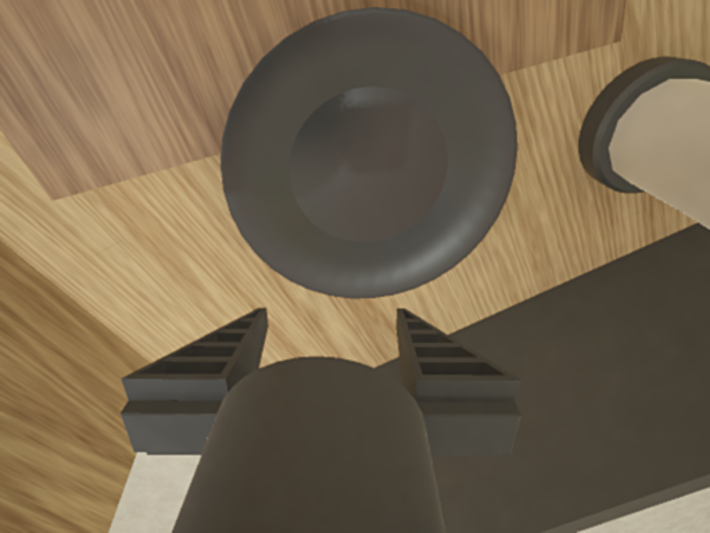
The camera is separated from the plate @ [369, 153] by 279 millimetres.
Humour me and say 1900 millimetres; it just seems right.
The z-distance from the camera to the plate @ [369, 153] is 279 millimetres.
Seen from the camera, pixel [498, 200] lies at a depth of 292 millimetres.
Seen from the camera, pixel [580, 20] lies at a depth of 252 millimetres.
